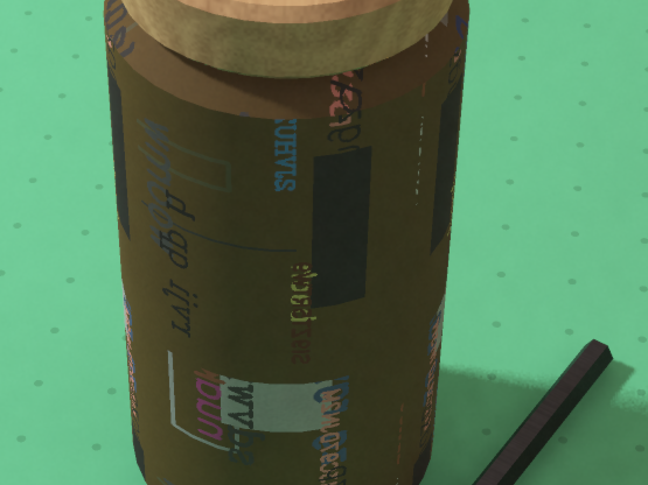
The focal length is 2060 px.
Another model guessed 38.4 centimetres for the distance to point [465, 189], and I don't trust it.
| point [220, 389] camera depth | 39.3 centimetres |
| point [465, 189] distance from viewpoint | 51.4 centimetres |
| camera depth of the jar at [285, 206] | 35.7 centimetres |
